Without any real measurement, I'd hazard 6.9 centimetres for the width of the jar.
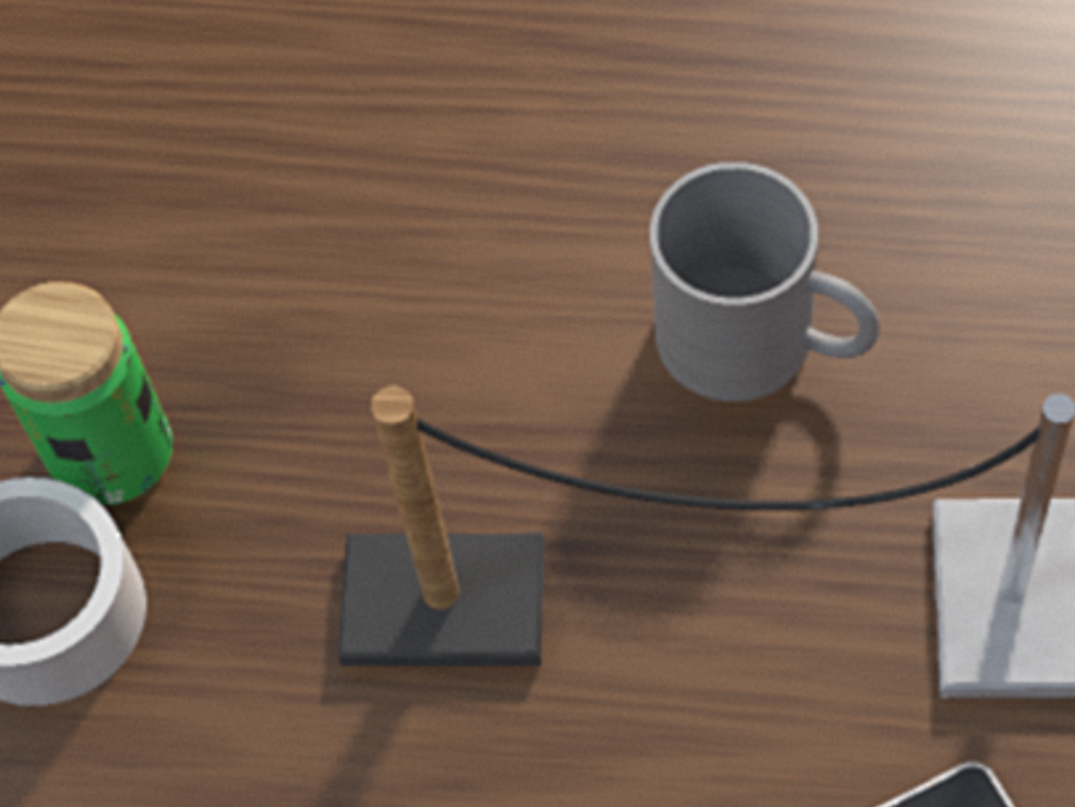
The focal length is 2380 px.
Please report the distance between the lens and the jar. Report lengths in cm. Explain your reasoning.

Actual size ≈ 5.8 cm
Edges: (22, 422), (138, 364)
Size in pixels = sqrt((138 - 22)^2 + (422 - 364)^2) = 130 px
Depth = focal length * actual size / size in pixels = 2380 * 5.8 / 130 = 106.2 cm
